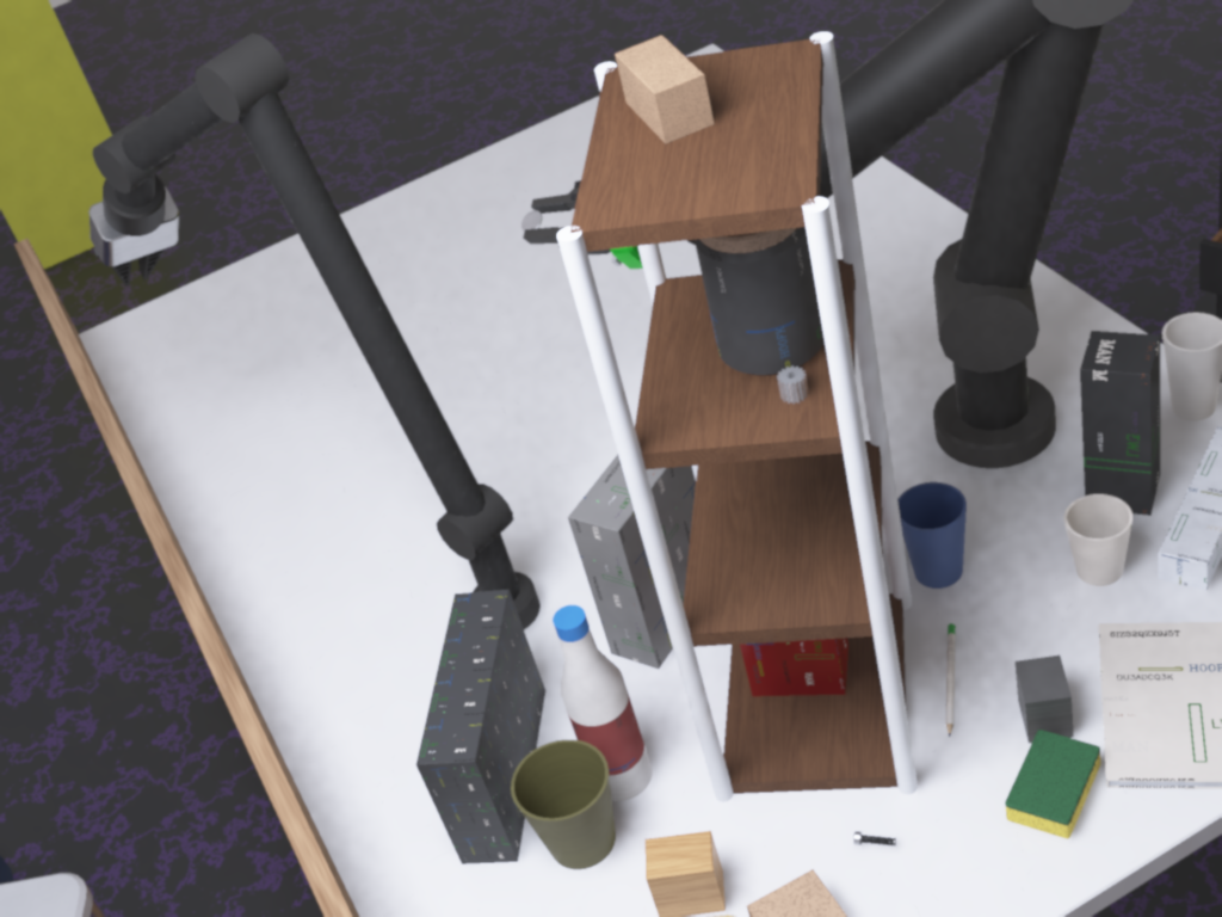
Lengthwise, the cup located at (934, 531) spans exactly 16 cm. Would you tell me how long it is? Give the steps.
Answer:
Actual size ≈ 16.0 cm, as given
No estimate is needed, so the answer is 16.0 cm.
